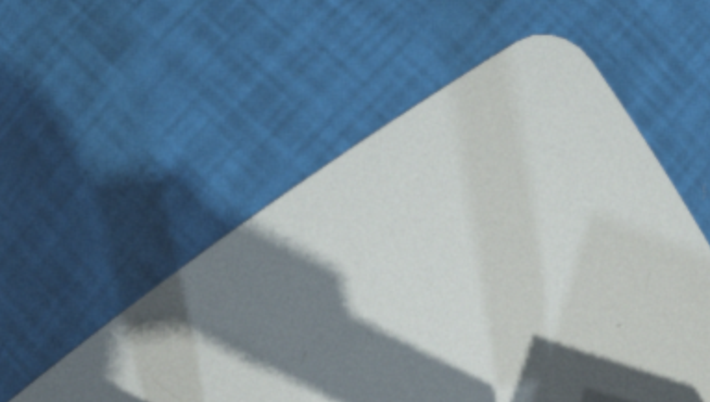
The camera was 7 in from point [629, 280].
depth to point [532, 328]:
6.9 in.
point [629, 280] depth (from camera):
7 in.
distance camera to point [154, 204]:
7 in.
